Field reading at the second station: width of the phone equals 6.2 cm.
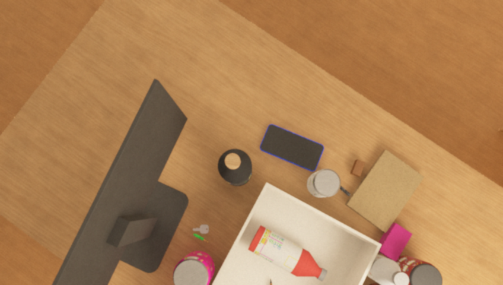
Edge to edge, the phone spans 6.2 cm.
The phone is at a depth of 96 cm.
